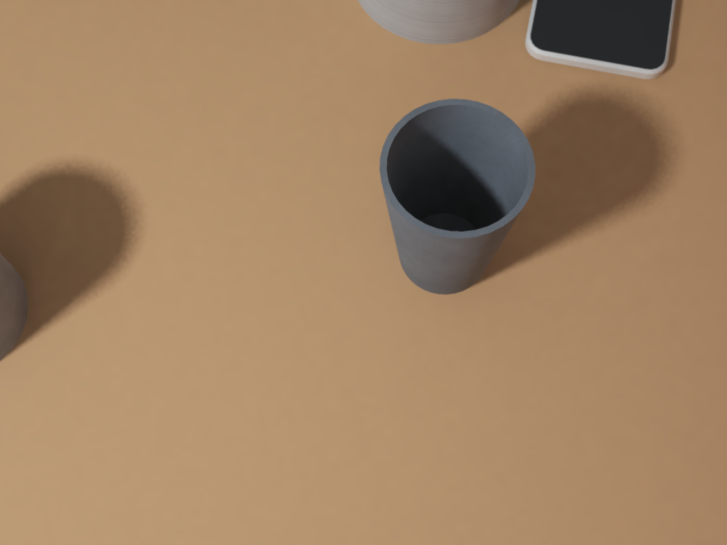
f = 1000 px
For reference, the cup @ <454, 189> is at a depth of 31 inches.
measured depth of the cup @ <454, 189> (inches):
31
